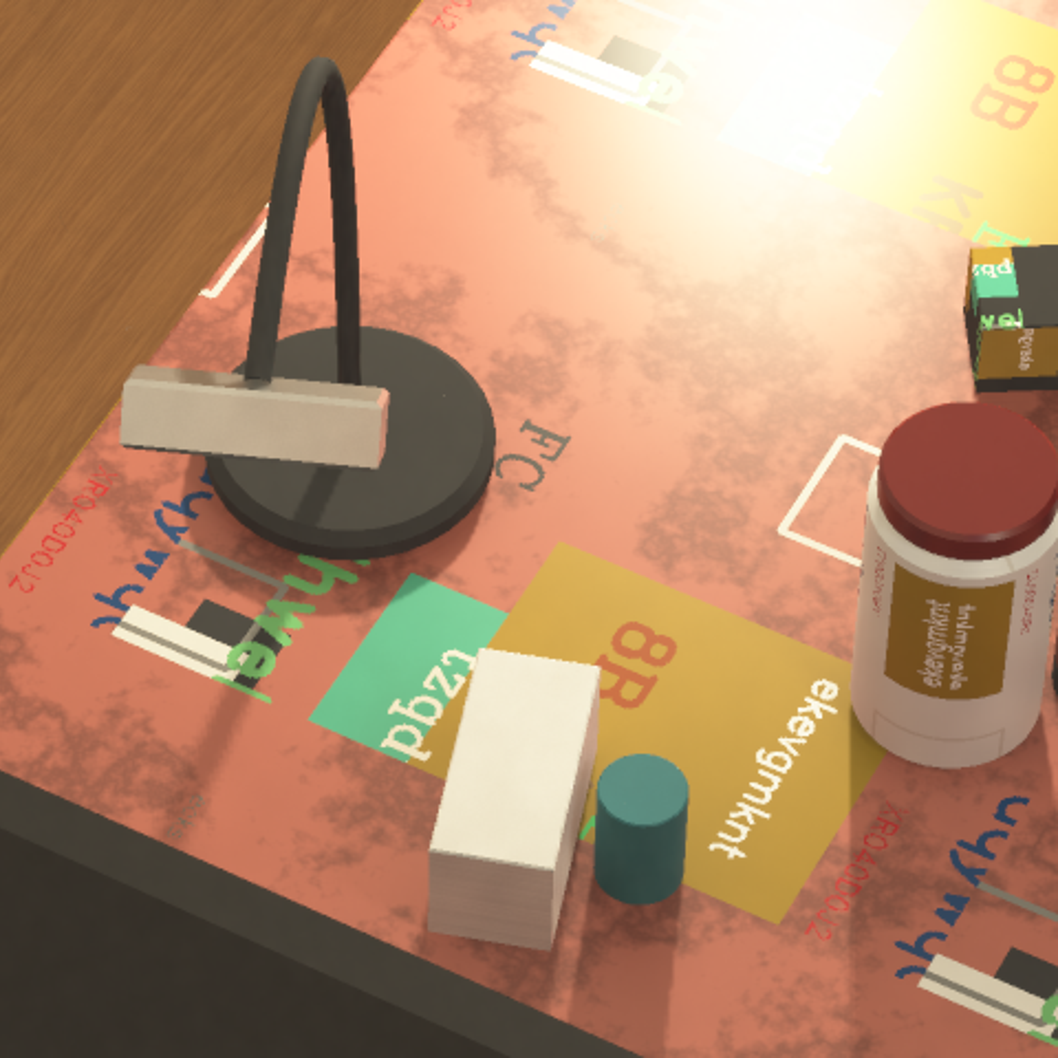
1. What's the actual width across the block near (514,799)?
Close to 0.05 m.
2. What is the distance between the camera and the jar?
The camera is 2.4 m from the jar.
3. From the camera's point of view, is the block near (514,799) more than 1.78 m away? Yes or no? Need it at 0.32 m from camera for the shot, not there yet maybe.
yes
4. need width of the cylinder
It's about 0.03 m across.
